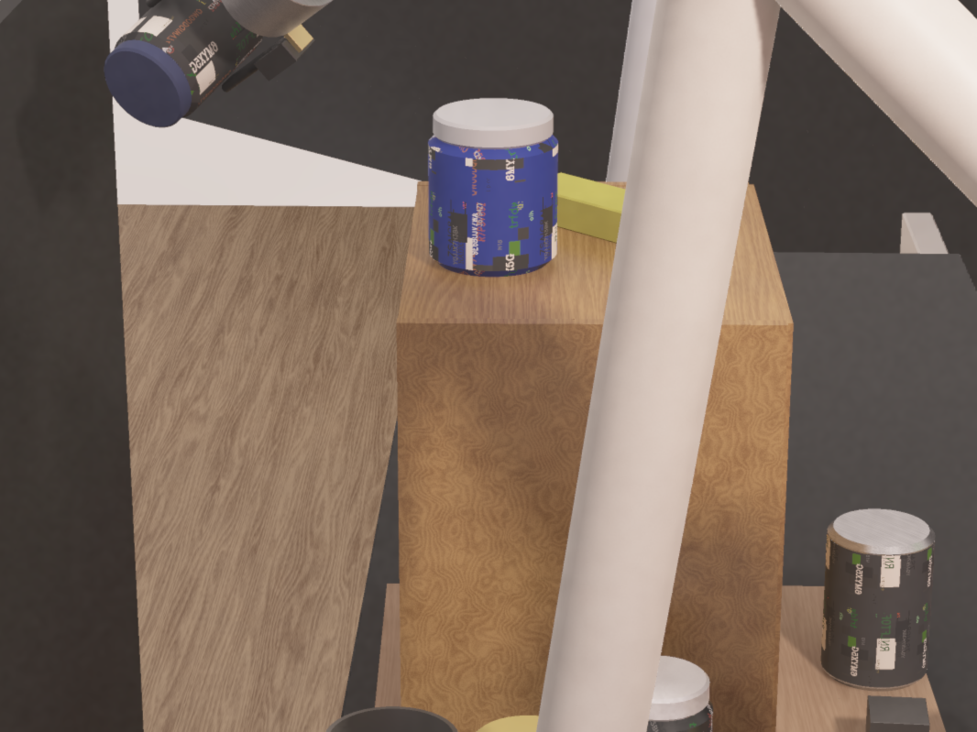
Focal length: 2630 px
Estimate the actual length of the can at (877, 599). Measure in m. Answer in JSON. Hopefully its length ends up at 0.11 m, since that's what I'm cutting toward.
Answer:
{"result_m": 0.13}
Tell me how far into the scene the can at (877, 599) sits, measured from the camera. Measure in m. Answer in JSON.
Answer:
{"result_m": 1.8}
